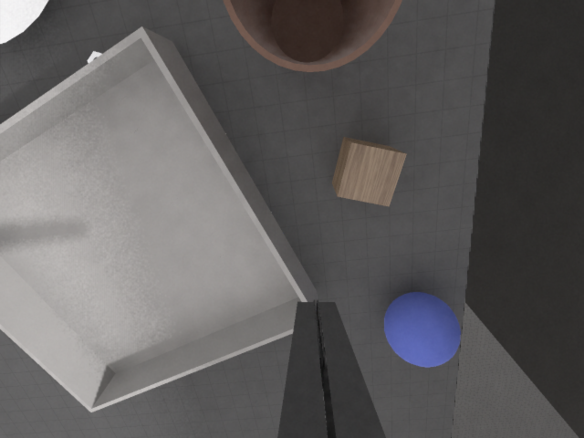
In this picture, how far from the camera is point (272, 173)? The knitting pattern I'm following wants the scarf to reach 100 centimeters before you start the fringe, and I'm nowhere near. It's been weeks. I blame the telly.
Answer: 26.2 centimeters.
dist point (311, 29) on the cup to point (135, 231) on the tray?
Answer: 23.5 centimeters.
